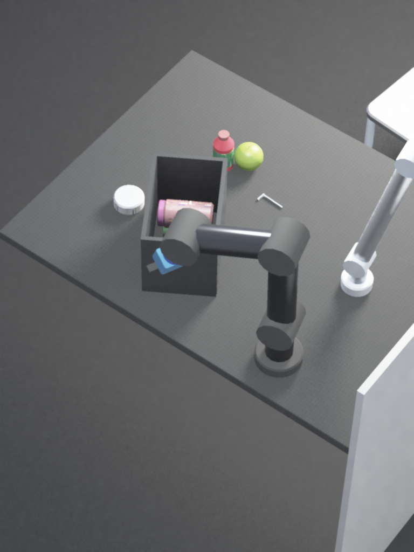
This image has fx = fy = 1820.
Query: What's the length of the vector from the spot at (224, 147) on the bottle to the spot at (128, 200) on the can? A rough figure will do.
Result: About 0.3 metres.
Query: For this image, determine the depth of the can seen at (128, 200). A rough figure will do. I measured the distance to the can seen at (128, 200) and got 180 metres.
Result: Roughly 5 metres. The 180 metres figure must have the wrong number or unit.
